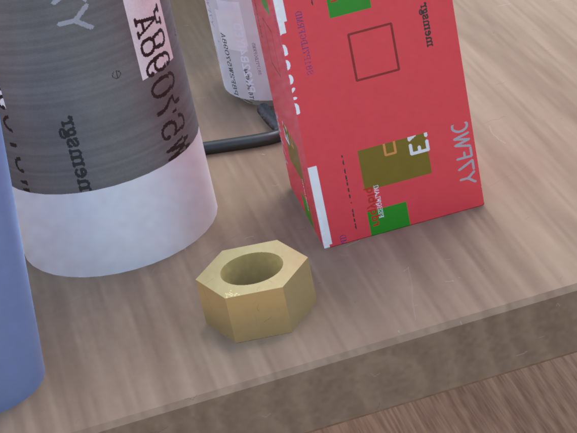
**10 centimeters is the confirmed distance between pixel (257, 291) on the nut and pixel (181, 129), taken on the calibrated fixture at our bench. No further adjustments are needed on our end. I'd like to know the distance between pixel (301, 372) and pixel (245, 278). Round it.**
6 centimeters.

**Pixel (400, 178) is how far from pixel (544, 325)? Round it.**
9 centimeters.

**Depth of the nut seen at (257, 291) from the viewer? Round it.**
65 centimeters.

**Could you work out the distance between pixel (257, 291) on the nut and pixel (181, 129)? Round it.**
10 centimeters.

